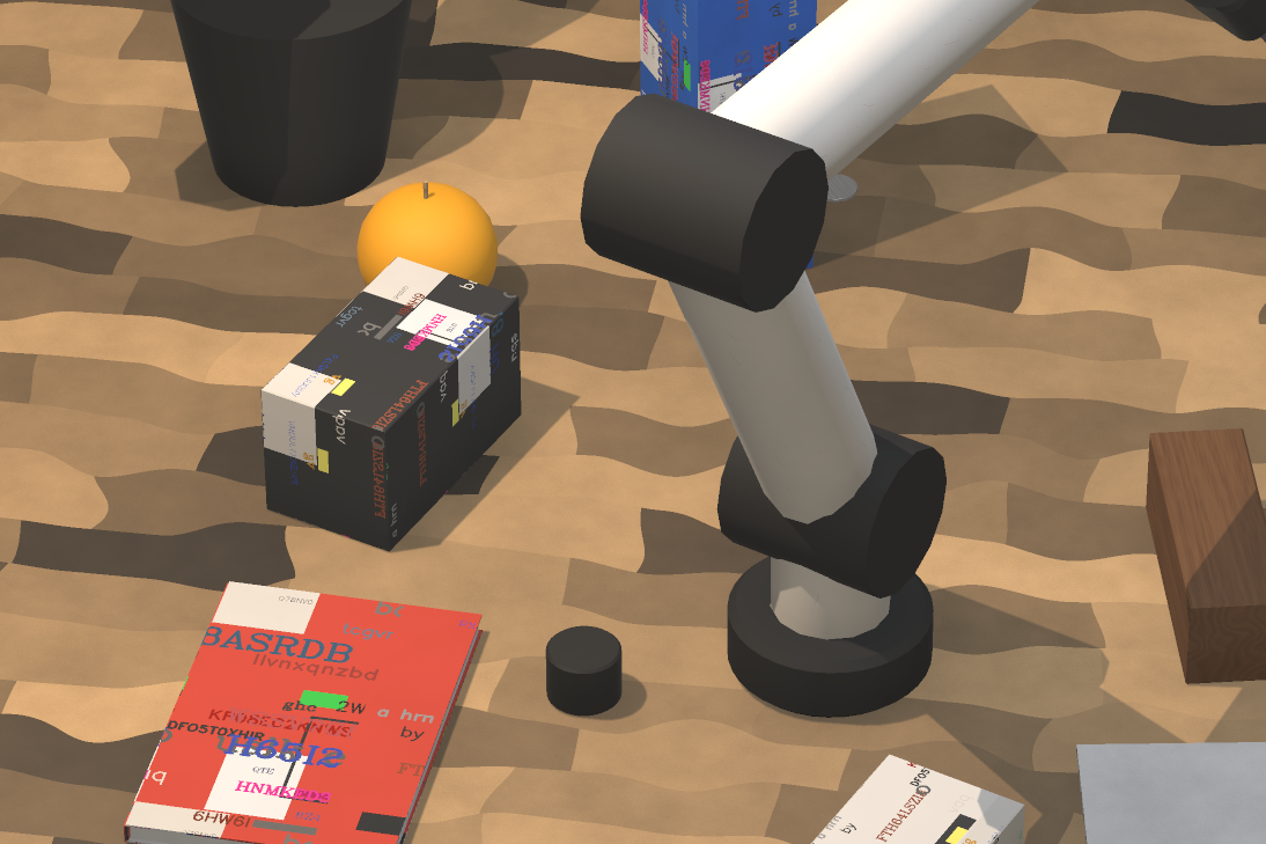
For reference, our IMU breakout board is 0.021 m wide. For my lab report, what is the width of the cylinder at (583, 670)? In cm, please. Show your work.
Distance from the camera ~ 312.2 cm
Edge pixels: (546, 671), (620, 671)
Size in the image = 620 - 546 = 74 px
Focal length ~ 6460 px
Actual size = distance from the camera * size in the image / focal length = 312.2 * 74 / 6460 = 3.6 cm
